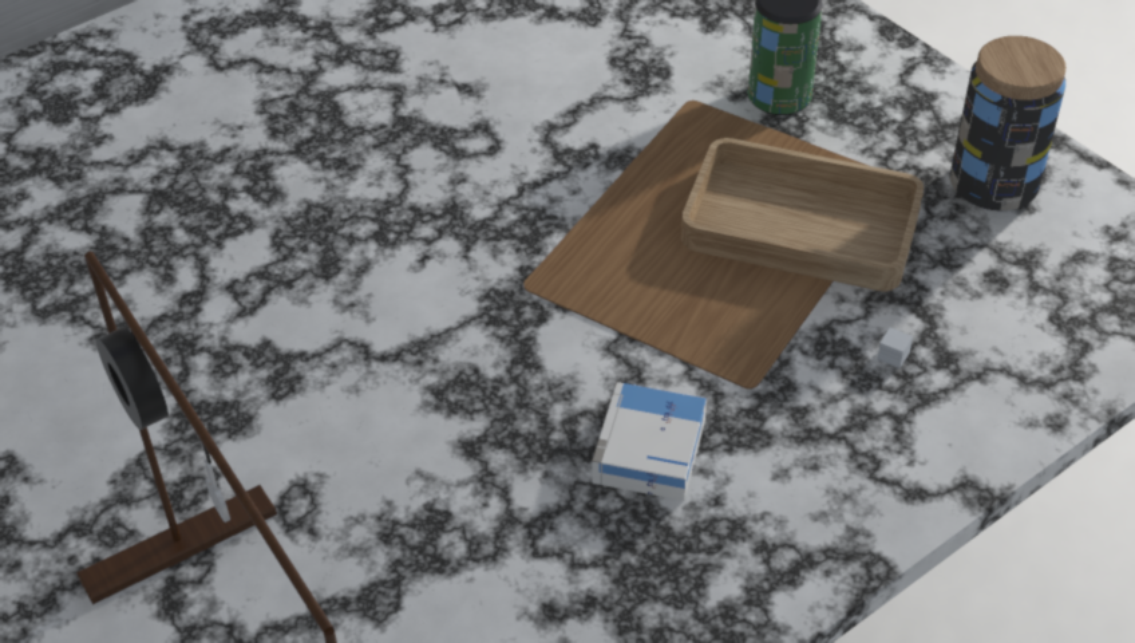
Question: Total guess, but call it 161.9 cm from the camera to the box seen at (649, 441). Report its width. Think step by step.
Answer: Distance from the camera ≈ 137.6 cm
Opposite edges: (602, 431), (696, 449)
Apparent span = √((696 − 602)² + (449 − 431)²) = 96 px
Focal length ≈ 1670 px
Actual span = distance from the camera × apparent span ÷ focal length = 137.6 × 96 ÷ 1670 = 7.9 cm
